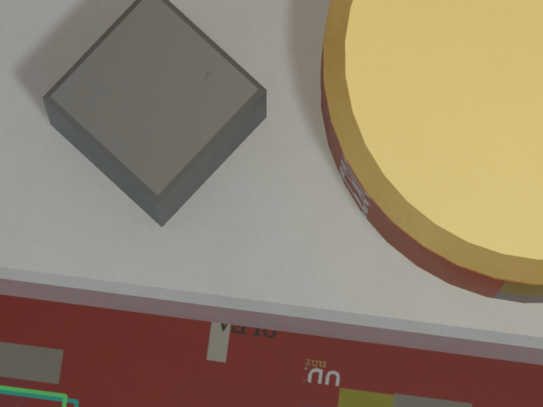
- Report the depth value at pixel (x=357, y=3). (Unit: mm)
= 672
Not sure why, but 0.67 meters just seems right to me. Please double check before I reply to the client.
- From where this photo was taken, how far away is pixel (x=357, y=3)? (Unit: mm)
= 672
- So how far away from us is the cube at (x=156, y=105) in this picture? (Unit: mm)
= 675
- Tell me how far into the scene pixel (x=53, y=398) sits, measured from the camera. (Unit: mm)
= 1355
